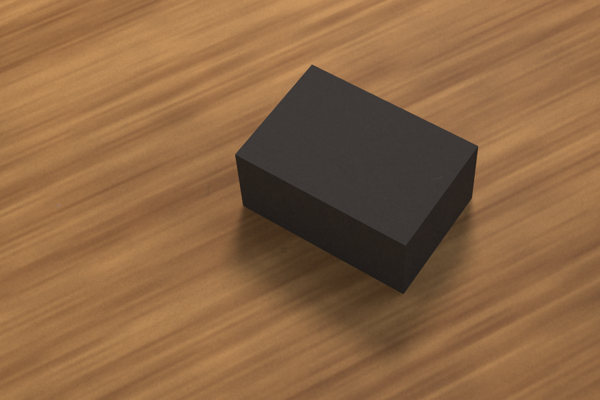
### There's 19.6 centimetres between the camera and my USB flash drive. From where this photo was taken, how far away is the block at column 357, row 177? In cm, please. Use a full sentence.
The z-distance from the camera to the block at column 357, row 177 is 38.6 centimetres.

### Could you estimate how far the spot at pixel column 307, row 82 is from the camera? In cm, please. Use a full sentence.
The spot at pixel column 307, row 82 has a depth from the camera of 40.8 centimetres.

